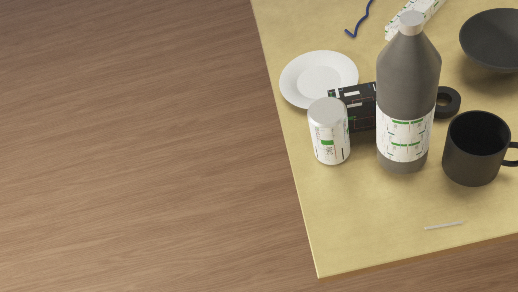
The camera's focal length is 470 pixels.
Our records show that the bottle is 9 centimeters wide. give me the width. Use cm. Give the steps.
Physical size = 9.0 cm (as stated)
Answer: 9.0 cm
